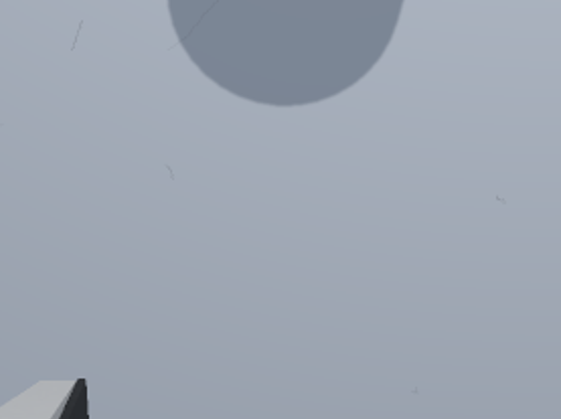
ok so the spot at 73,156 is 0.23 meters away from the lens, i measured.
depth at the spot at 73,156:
0.23 meters
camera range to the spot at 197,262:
0.238 meters
